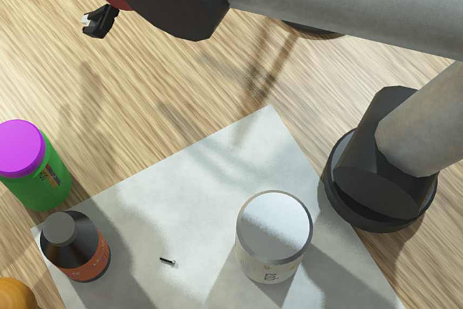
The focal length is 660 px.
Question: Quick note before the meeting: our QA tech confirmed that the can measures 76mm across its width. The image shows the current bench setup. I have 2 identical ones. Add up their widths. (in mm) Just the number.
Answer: 152

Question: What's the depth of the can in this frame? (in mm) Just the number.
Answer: 669

